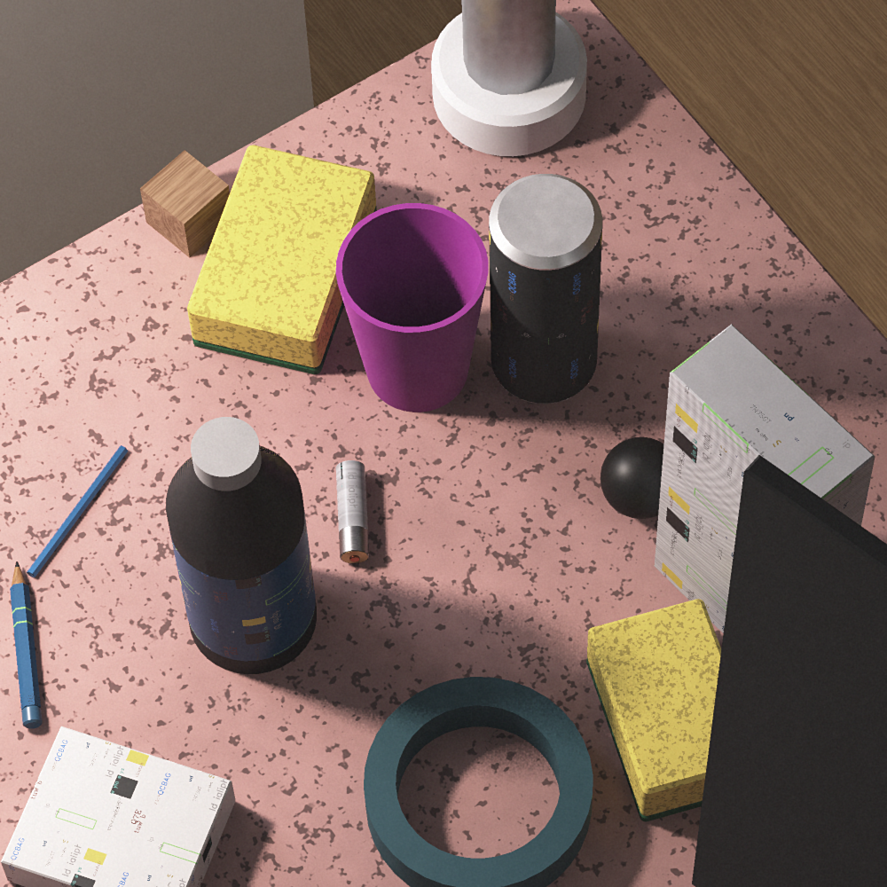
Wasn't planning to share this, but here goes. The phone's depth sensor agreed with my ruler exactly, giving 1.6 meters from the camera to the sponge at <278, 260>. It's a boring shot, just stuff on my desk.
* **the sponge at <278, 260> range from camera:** 1.6 meters
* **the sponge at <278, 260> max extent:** 0.1 meters
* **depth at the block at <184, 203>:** 1.6 meters
